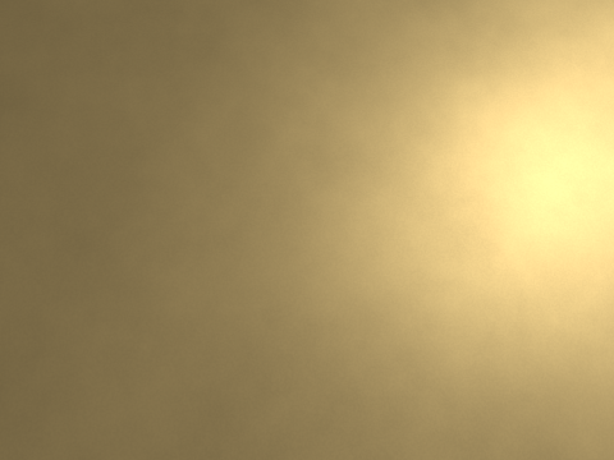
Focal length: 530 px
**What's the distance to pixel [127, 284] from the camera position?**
Around 19.1 cm.

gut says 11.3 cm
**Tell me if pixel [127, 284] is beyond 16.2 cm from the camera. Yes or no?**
Yes.

